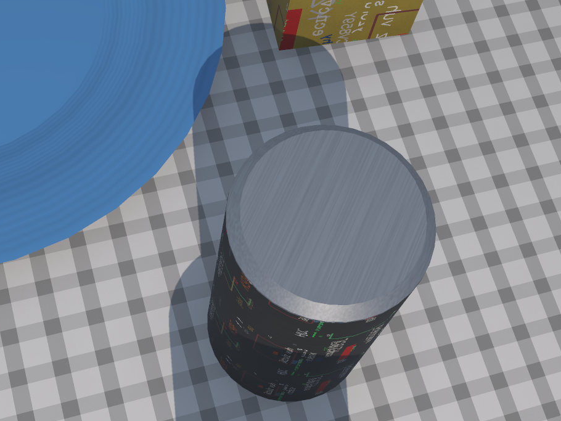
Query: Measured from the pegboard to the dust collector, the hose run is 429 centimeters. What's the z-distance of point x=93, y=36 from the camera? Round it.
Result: 45 centimeters
